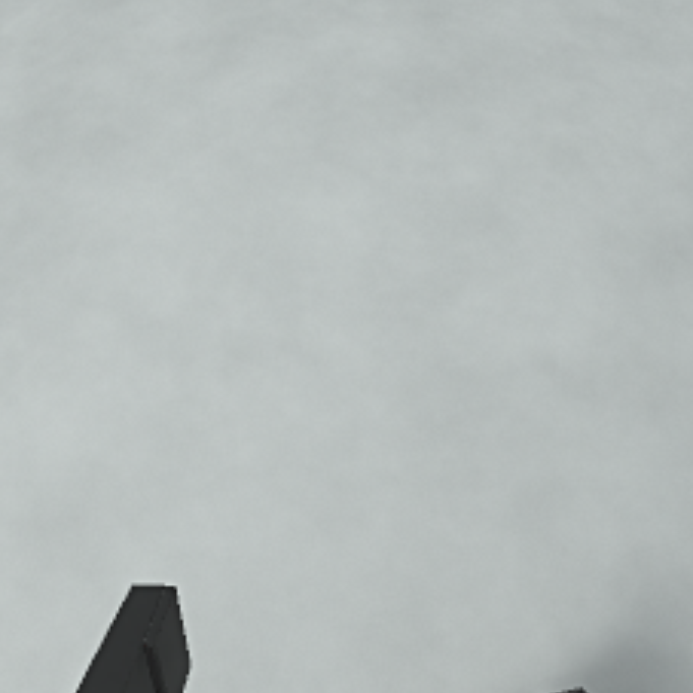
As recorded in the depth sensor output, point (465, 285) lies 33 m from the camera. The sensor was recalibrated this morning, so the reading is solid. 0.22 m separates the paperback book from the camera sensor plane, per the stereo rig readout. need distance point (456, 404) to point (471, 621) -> Around 0.087 m.
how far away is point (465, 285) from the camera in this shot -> That 33 m doesn't fit this picture. I'd estimate 0.332 m.
